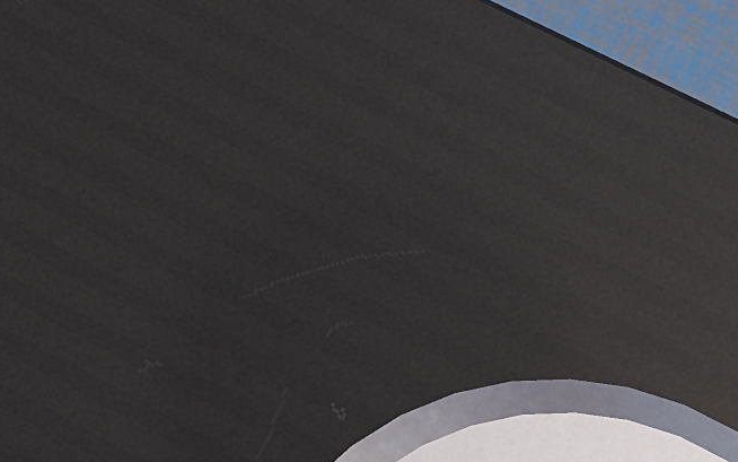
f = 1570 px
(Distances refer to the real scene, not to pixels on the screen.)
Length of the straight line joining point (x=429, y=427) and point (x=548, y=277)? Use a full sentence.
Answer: The vector from point (x=429, y=427) to point (x=548, y=277) has a length of 5.2 inches.
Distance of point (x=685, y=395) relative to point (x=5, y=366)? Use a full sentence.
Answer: Between point (x=5, y=366) and point (x=685, y=395), the distance is 4.7 inches.
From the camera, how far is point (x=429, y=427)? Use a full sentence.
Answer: Relative to the camera, point (x=429, y=427) sits at a depth of 6 inches.
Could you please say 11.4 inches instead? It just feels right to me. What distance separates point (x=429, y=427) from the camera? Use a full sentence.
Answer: Seen from the camera, point (x=429, y=427) lies at a depth of 6 inches.
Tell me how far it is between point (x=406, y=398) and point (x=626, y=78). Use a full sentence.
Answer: The straight-line distance between point (x=406, y=398) and point (x=626, y=78) is 2.8 inches.
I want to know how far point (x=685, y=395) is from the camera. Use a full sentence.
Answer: The distance between the lens and point (x=685, y=395) is 10.8 inches.
